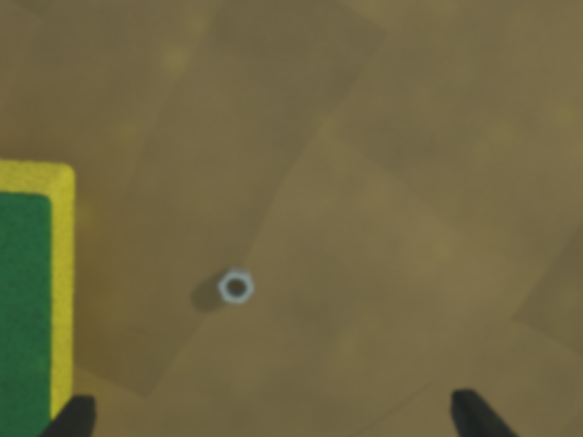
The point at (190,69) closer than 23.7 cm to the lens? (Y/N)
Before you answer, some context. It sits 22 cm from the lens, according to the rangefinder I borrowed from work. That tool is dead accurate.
Y
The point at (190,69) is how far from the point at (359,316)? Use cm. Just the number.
8.6
